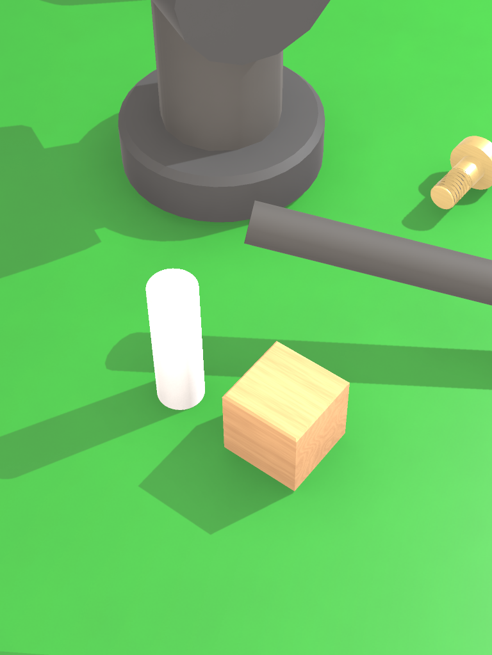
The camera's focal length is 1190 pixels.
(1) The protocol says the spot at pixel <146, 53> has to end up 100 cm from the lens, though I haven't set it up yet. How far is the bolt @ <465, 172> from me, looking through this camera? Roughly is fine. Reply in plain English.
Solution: The camera depth at the bolt @ <465, 172> is 67 cm.
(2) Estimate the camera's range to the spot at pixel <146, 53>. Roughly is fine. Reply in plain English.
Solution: The depth of the spot at pixel <146, 53> is 78 cm.
